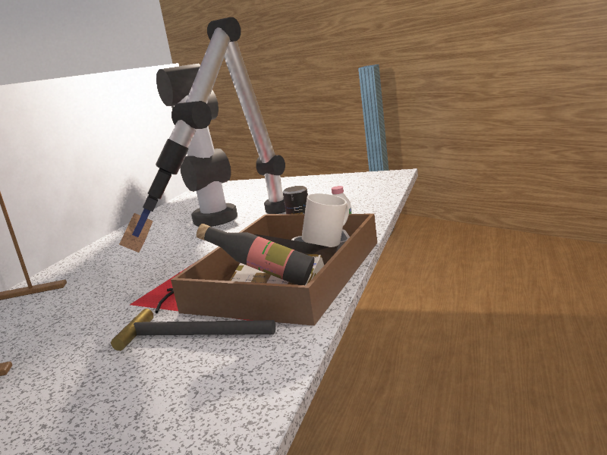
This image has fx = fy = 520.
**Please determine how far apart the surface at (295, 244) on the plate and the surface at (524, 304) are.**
70.8 in

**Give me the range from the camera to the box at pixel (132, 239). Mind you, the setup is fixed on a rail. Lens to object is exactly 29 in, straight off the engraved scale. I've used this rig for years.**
29 in

